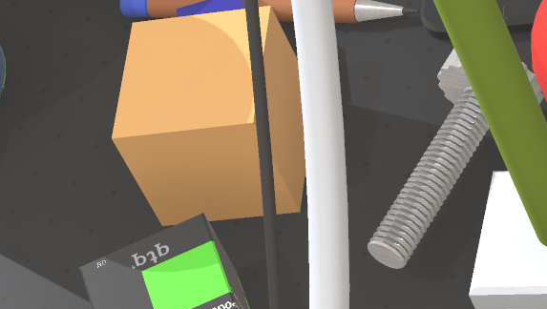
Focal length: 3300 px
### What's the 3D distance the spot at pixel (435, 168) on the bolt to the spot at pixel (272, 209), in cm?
Approximately 29.1 cm

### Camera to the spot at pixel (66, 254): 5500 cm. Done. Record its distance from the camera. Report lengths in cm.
About 126.9 cm, going by the photo. Is 5500 cm a typo?

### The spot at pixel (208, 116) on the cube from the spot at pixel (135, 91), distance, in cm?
Approximately 3.6 cm

